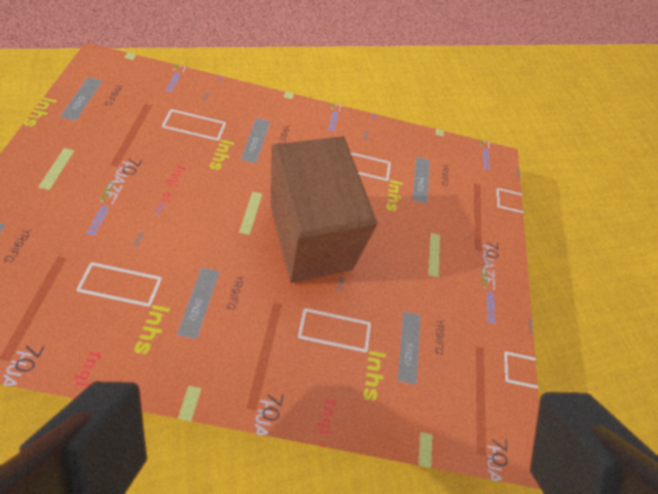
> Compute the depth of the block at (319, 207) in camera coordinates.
Roughly 10.1 cm from the viewpoint.
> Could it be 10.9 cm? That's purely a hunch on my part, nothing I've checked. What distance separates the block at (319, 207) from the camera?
Maybe 10.1 cm.
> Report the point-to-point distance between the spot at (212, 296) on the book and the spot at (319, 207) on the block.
I get 4.9 cm.
